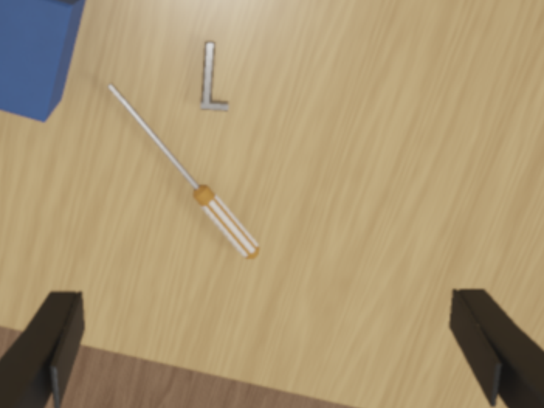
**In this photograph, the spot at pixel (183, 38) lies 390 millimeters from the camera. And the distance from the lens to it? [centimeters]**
39

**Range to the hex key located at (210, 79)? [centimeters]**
39.4

